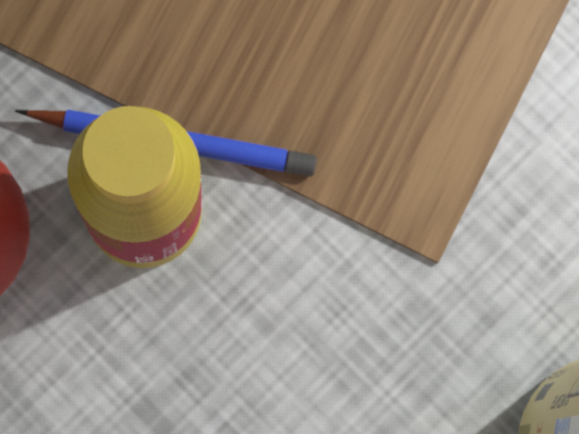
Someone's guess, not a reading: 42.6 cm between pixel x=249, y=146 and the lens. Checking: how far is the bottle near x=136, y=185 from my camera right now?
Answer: 48.9 cm.
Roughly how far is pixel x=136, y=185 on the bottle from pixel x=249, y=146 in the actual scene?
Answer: 11.1 cm.
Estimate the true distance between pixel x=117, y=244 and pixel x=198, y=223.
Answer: 5 cm.
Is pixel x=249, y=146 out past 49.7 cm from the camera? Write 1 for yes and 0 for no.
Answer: 1
